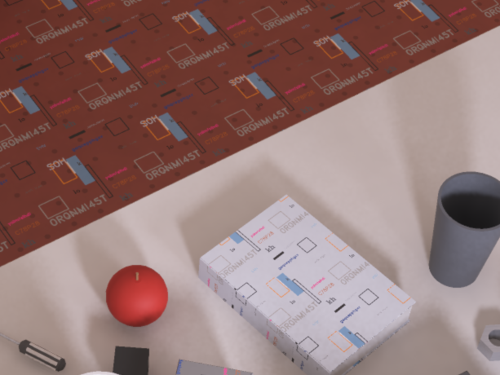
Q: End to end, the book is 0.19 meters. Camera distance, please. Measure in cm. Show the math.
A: Physical span ≈ 19.0 cm (from the question)
Opposite edges: (239, 229), (374, 350)
Apparent span = √((374 − 239)² + (350 − 229)²) = 181 px
Focal length ≈ 1390 px
Depth = focal length × physical span ÷ apparent span = 1390 × 19.0 ÷ 181 = 145.9 cm
